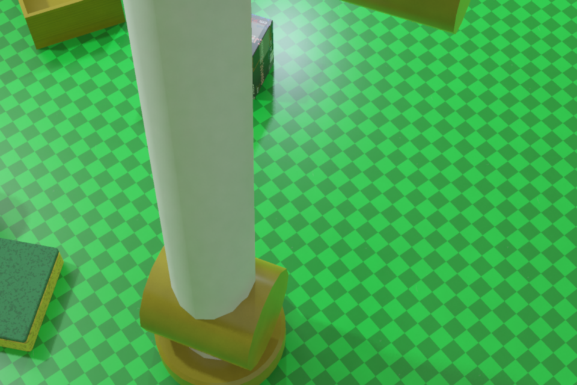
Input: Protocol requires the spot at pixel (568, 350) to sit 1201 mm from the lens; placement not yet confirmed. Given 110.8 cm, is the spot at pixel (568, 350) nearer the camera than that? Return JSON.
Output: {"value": true}
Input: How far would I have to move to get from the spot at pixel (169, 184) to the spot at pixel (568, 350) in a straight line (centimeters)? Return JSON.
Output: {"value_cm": 50.3}
